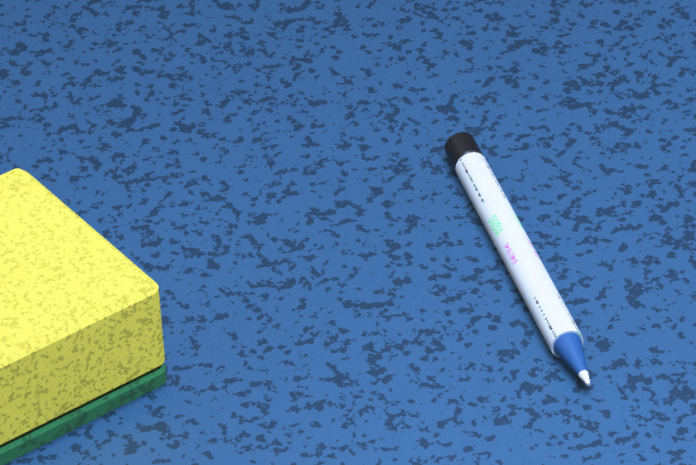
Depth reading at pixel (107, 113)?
40.6 inches
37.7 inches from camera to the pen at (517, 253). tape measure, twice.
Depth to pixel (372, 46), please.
41.5 inches
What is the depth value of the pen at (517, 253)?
37.7 inches
